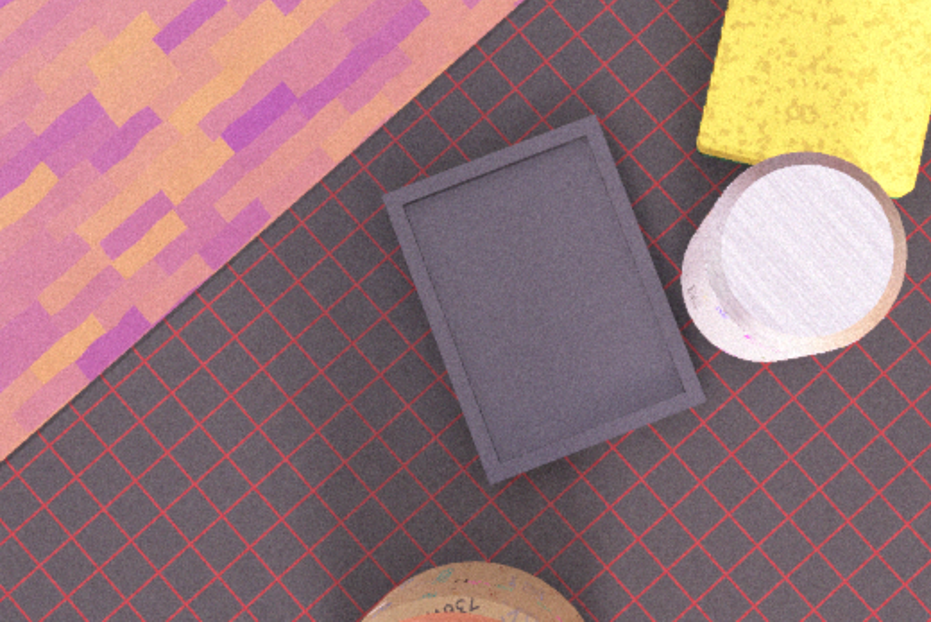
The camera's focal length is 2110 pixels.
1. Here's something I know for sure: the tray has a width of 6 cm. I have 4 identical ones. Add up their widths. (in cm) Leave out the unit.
24
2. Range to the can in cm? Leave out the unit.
45
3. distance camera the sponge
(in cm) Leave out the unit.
55
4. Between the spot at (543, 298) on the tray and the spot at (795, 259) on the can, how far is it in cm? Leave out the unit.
12
